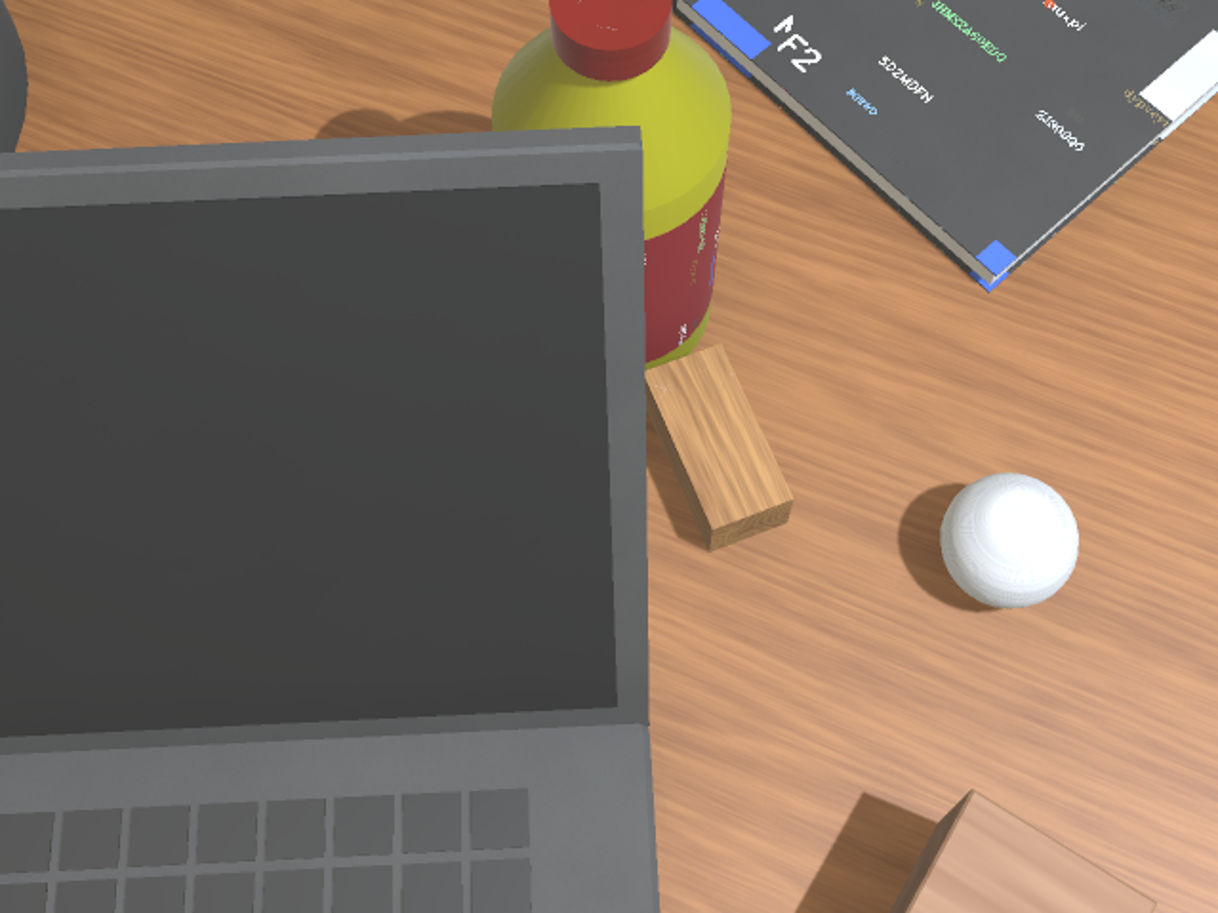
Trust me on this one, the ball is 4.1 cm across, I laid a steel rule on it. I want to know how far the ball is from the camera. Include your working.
True size = 4.1 cm, as given
Edge pixels: (940, 540), (1077, 540)
Size in the image = 1077 - 940 = 137 px
Focal length ≈ 1650 px
Depth = focal length × true size / size in the image = 1650 × 4.1 / 137 = 49.4 cm
